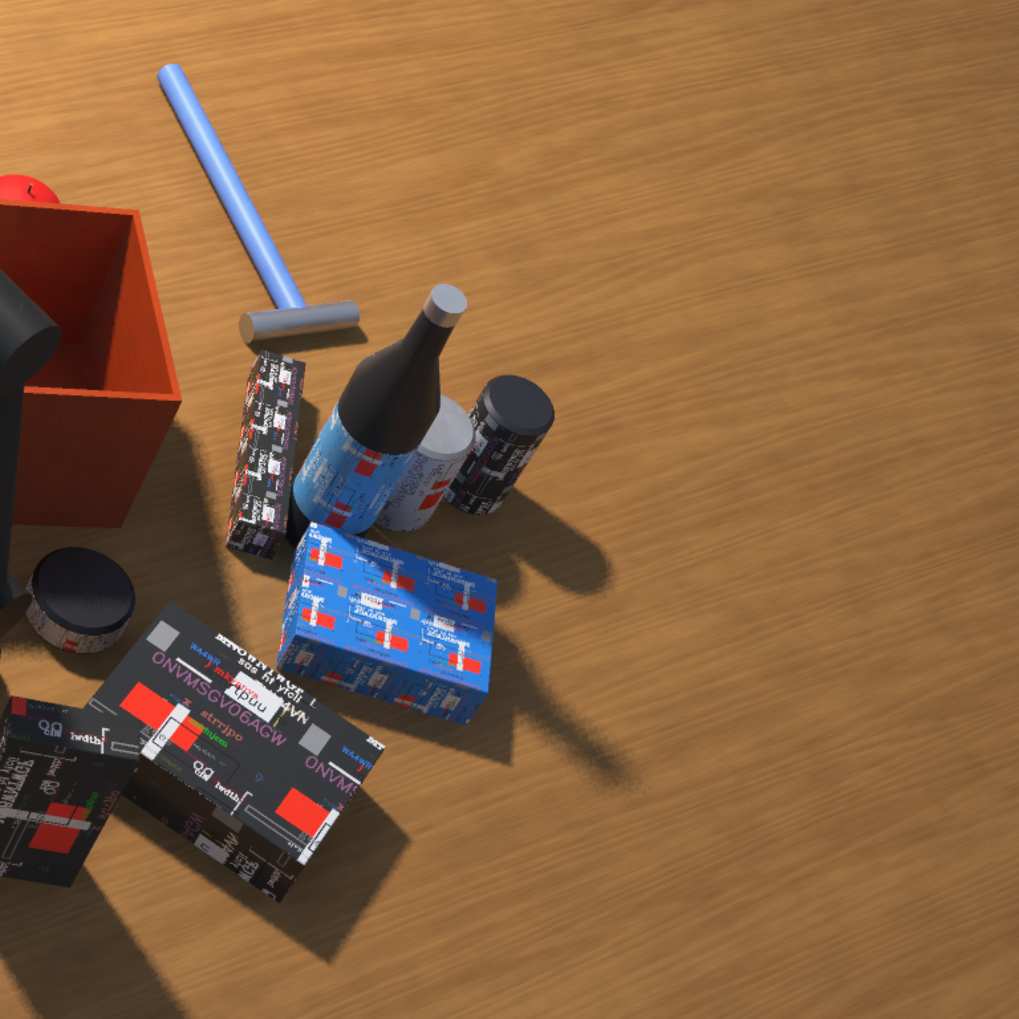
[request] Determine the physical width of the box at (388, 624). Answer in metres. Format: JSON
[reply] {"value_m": 0.17}
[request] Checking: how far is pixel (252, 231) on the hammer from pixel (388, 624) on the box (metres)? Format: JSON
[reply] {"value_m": 0.45}
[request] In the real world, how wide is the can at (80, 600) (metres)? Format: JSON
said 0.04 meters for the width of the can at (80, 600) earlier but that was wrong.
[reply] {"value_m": 0.08}
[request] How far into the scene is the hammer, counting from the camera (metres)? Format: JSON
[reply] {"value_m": 2.64}
